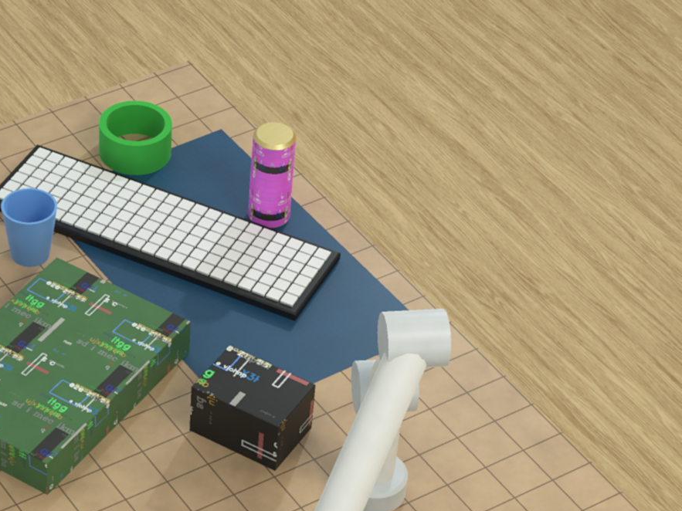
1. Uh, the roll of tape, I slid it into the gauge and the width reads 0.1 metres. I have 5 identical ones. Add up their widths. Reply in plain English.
Going by the figure you gave, it's 0.5 metres.
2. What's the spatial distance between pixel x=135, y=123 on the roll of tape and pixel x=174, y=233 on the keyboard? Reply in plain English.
It comes to 0.24 metres.
